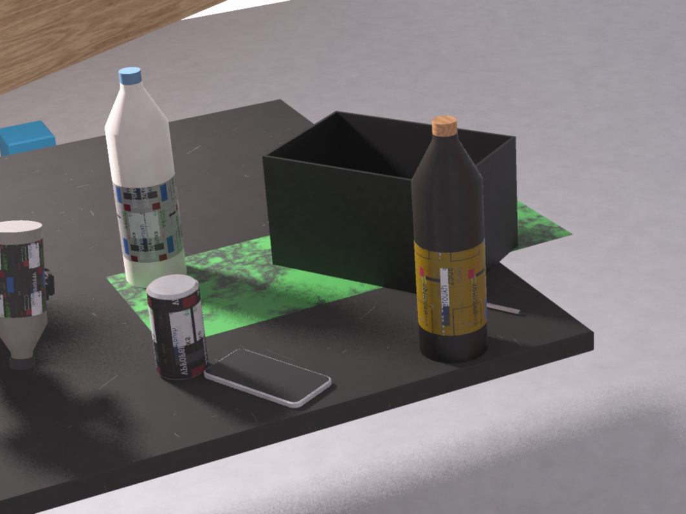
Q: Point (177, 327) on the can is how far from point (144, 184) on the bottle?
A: ~0.3 m
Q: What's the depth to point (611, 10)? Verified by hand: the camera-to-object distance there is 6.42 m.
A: From what you told me, 6.42 m.
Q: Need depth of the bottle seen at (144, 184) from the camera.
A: That's 2.12 m.
